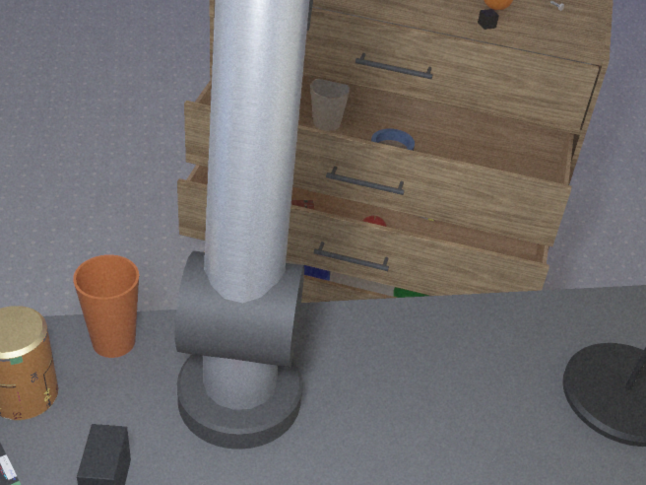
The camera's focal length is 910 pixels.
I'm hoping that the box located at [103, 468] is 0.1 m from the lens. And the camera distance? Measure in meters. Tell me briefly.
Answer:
Somewhere near 0.897 m.
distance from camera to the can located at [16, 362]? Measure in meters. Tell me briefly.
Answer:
Maybe 0.939 m.
